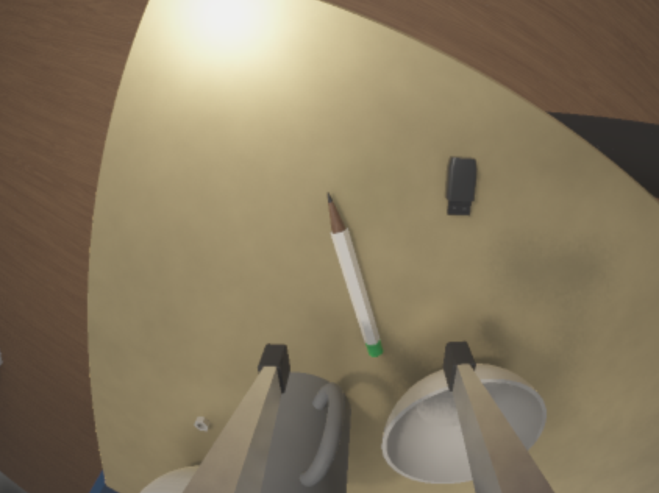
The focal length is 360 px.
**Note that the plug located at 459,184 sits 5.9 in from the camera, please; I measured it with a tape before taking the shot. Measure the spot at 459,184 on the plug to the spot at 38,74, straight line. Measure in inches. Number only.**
44

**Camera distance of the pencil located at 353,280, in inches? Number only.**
6.8

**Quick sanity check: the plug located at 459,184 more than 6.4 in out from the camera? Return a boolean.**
false

